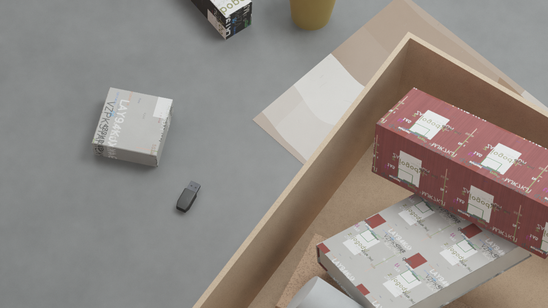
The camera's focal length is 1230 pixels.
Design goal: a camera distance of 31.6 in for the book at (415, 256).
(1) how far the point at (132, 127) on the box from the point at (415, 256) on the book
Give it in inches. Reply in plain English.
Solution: It's about 14.6 in.
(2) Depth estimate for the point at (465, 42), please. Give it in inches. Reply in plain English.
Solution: That's 58.6 in.
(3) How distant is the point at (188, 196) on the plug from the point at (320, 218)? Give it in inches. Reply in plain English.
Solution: Roughly 5.8 in.
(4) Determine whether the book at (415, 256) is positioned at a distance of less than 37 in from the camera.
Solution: No.
